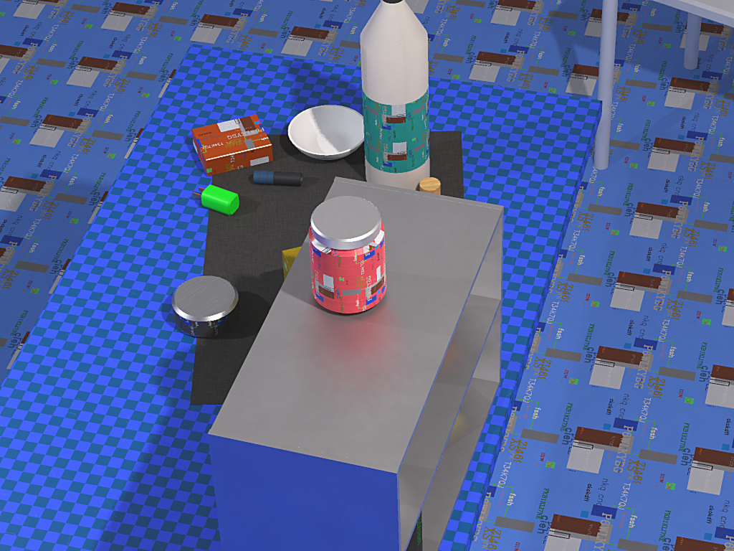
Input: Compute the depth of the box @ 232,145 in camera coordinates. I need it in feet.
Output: Maybe 9.4 ft.
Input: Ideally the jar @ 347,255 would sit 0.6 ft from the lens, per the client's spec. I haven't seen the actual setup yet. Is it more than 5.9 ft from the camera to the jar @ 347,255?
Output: Yes.
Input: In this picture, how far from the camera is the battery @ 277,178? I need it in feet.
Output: The battery @ 277,178 sits about 9.3 ft away.
